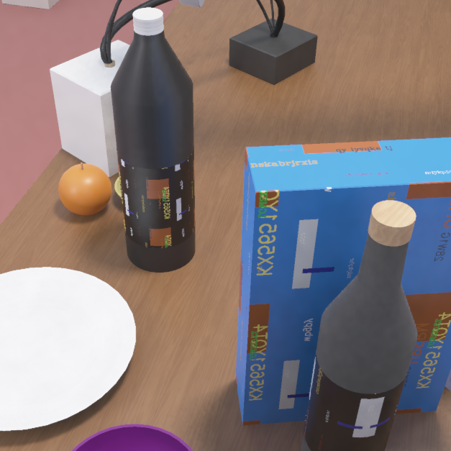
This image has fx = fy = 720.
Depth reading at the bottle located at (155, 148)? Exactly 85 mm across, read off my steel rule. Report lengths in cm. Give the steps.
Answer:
Actual size = 8.5 cm (from the question)
Opposite edges: (116, 140), (193, 139)
Size in pixels = sqrt((193 - 116)**2 + (140 - 139)**2) = 77 px
Depth = focal length * actual size / size in pixels = 720 * 8.5 / 77 = 79.5 cm
